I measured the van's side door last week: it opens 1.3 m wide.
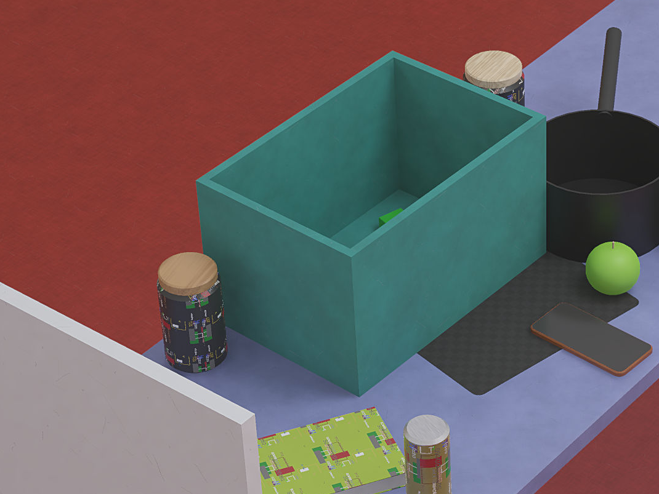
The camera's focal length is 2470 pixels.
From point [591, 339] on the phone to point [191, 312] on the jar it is 0.5 m.
